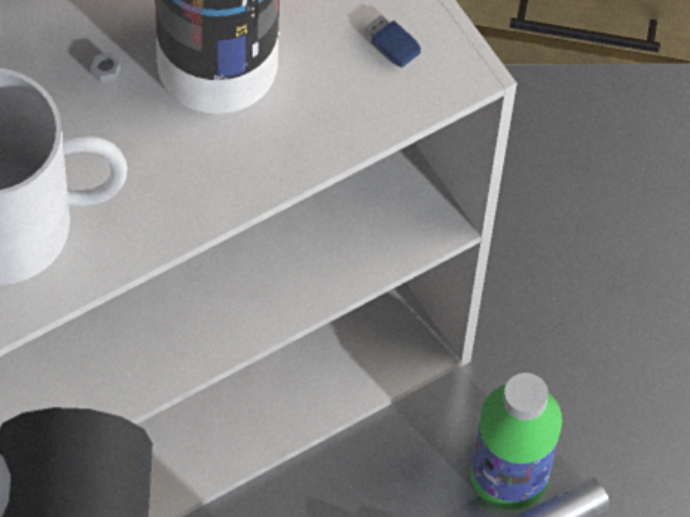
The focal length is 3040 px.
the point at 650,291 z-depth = 7.5 feet
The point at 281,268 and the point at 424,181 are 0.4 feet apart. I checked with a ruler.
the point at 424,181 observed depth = 7 feet
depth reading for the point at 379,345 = 7.5 feet
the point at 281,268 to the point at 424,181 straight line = 0.4 feet
